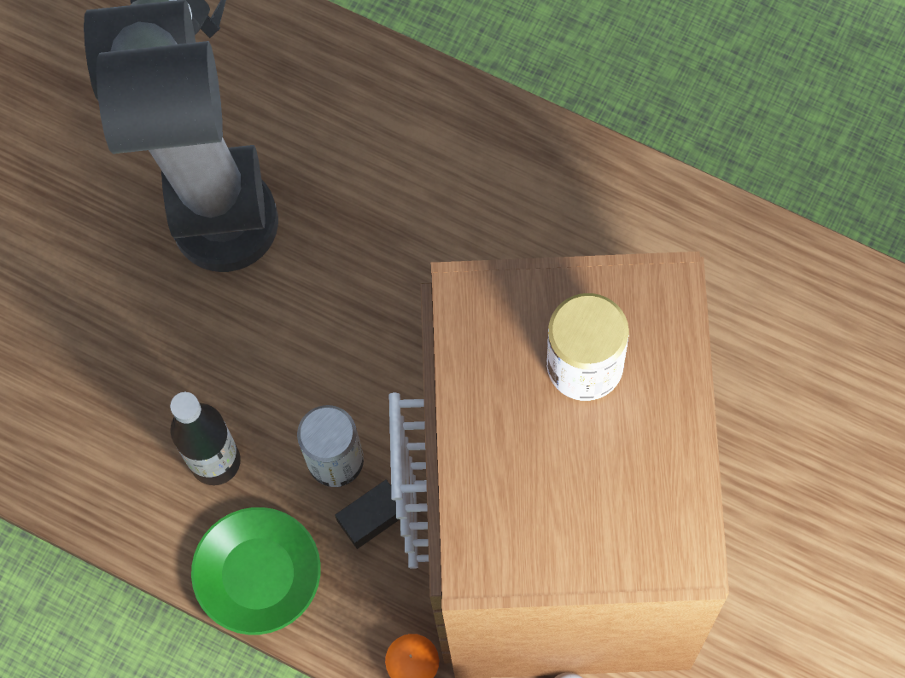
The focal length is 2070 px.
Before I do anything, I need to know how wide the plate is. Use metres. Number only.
0.15

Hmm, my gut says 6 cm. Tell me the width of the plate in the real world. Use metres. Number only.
0.15

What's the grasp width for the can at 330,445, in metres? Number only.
0.06

